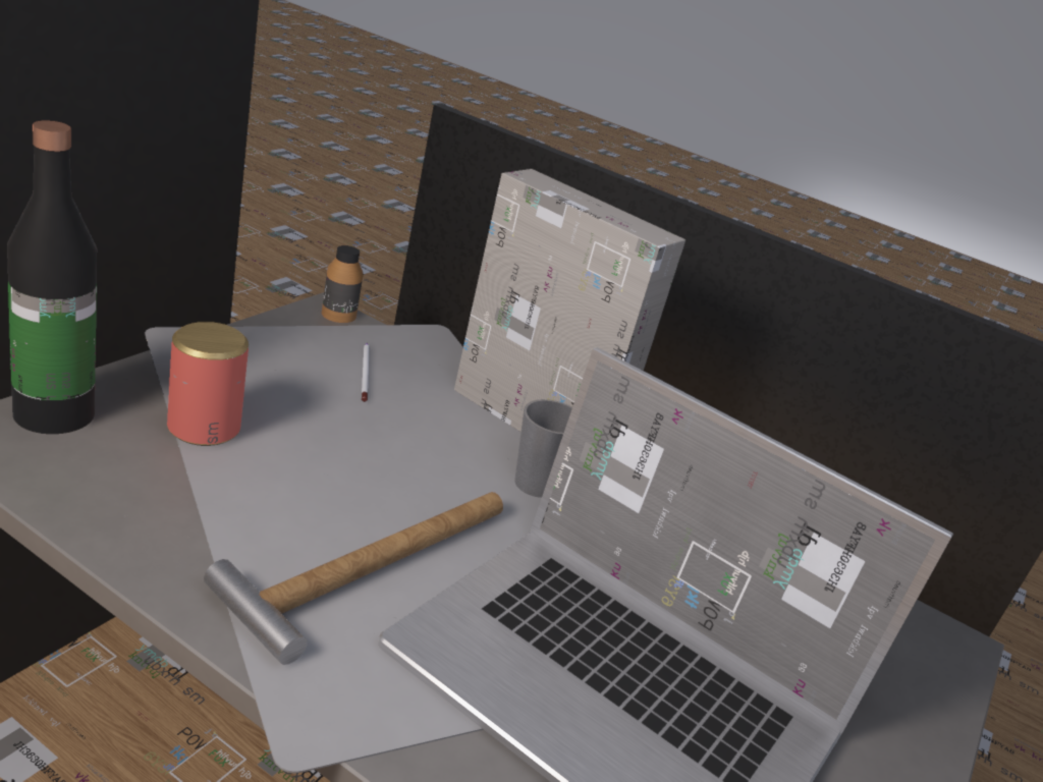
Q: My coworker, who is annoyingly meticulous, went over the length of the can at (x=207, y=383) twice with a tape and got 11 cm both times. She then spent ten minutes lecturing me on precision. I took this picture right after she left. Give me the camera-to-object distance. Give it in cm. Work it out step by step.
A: Real span ≈ 11.0 cm (from the question)
Opposite edges: (204, 445), (211, 323)
Span in the image = sqrt((211 - 204)^2 + (445 - 323)^2) = 122 px
Focal length ≈ 970 px
Depth = focal length * real span / span in the image = 970 * 11.0 / 122 = 87.5 cm
